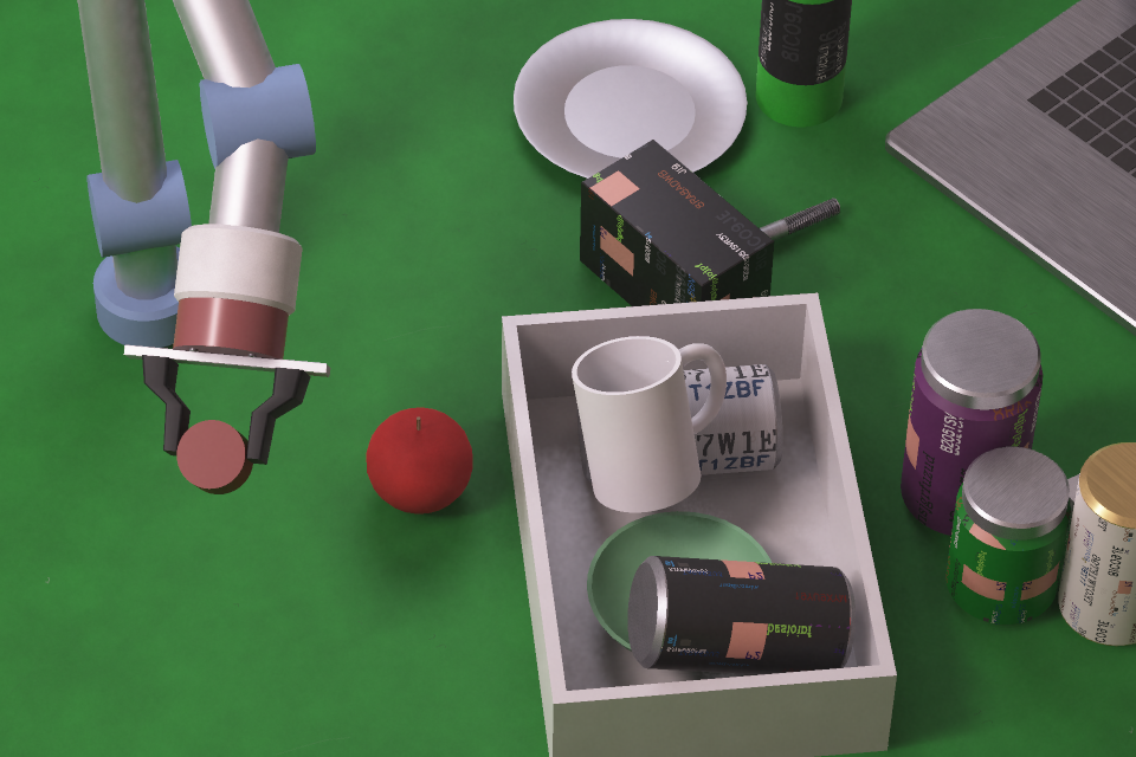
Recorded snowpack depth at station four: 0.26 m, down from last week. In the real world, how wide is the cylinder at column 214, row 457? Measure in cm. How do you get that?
Depth ~ 216.1 cm
Edge pixels: (188, 430), (242, 484)
Size in the image = sqrt((242 - 188)**2 + (484 - 430)**2) = 76 px
Focal length ~ 3820 px
Actual size = depth * size in the image / focal length = 216.1 * 76 / 3820 = 4.3 cm
